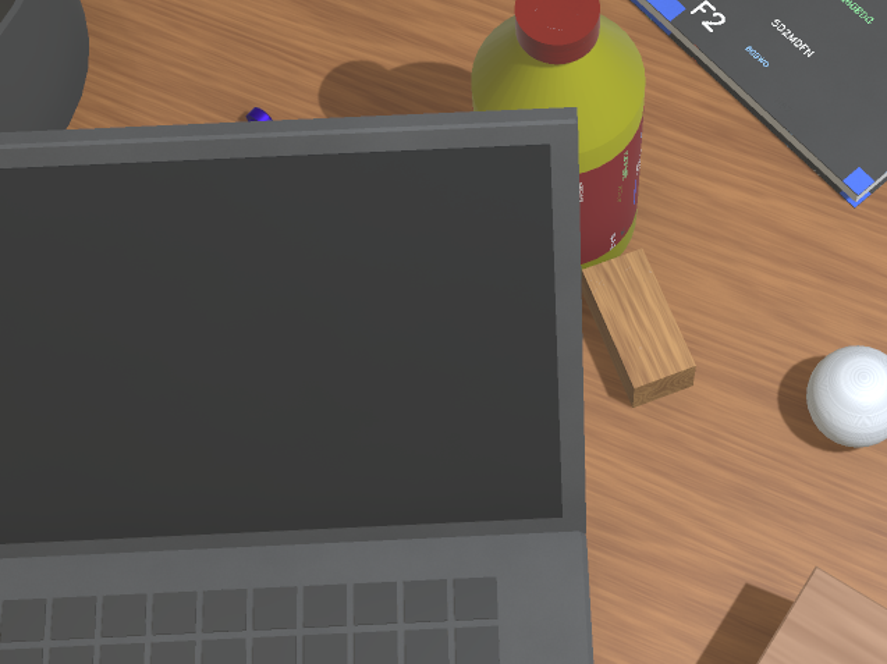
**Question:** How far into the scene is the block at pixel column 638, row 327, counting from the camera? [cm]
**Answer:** Approximately 80.2 cm.

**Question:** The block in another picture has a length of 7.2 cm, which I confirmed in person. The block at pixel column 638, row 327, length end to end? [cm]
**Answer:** It measures roughly 5.9 cm.

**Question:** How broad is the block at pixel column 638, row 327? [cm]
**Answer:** Close to 2.8 cm.

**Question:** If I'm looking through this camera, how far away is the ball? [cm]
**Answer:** Estimated at 77.1 cm.

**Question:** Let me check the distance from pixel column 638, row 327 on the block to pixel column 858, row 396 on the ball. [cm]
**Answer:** It's about 9.2 cm.

